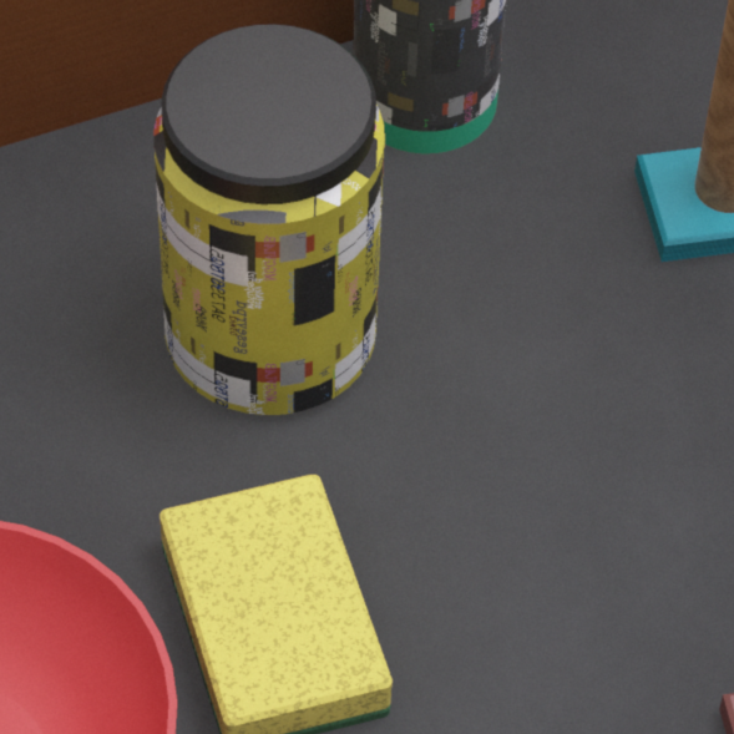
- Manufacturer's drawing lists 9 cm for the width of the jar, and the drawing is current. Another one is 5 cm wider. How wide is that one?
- That would be 14 cm.
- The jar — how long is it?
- The span of the jar along its longest direction is 17 cm.
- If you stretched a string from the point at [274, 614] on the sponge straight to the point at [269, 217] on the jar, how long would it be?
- The segment joining the point at [274, 614] on the sponge and the point at [269, 217] on the jar has a length of 16 cm.
